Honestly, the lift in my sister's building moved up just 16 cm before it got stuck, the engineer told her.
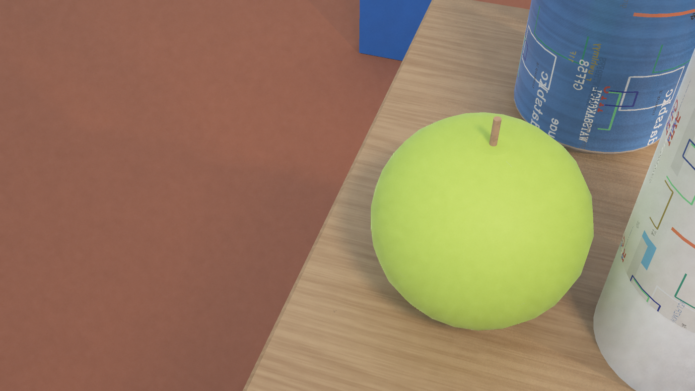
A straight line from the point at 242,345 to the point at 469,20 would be 87 cm long.
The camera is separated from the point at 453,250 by 23 cm.
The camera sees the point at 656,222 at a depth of 22 cm.
